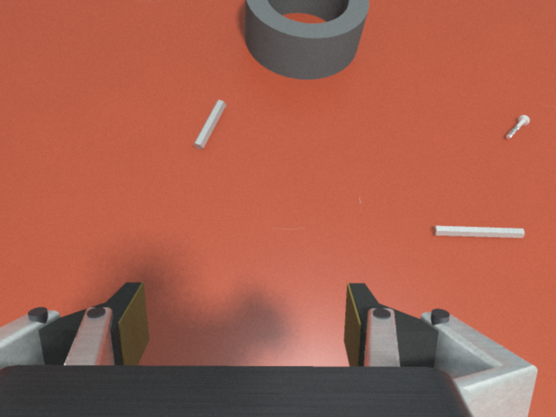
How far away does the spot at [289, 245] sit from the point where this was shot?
35 centimetres

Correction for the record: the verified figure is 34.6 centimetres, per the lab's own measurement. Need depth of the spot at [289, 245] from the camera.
34.6 centimetres

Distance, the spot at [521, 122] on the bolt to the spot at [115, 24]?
39 centimetres

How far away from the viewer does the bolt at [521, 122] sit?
41.6 centimetres

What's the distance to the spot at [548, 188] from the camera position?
39.1 centimetres

